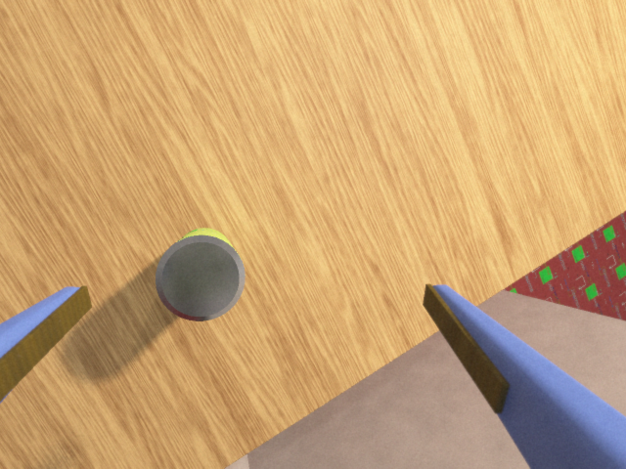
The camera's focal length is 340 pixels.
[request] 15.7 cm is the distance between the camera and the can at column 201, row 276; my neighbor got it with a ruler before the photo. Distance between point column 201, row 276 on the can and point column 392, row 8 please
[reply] 27.5 cm
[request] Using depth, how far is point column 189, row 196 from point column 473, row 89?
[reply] 26.7 cm
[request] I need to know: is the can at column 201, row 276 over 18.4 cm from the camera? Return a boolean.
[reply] False
